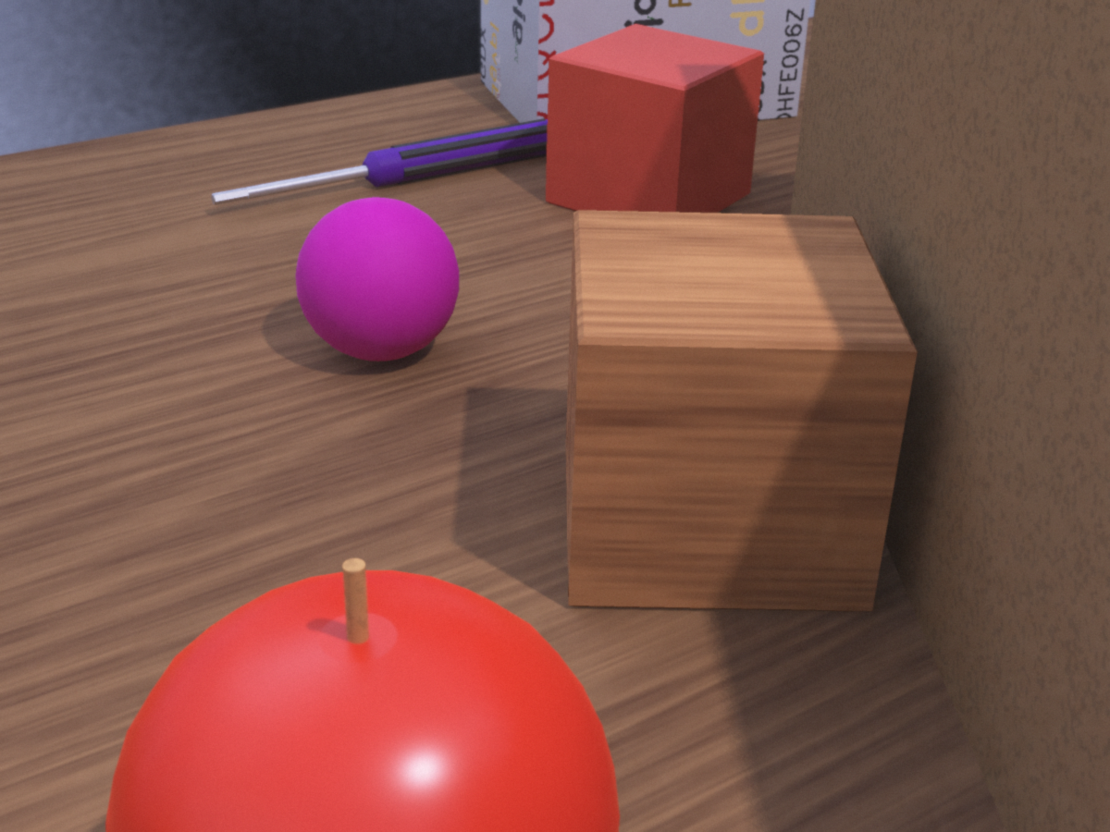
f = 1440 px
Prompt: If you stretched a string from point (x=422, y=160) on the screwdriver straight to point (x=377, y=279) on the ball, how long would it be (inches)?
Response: About 5 inches apart.

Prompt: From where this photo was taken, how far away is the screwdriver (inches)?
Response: 17 inches or so.

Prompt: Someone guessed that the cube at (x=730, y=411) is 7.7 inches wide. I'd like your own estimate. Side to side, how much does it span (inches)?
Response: It measures about 2.2 inches.

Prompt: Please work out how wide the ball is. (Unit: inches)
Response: That'd be about 1.4 inches.

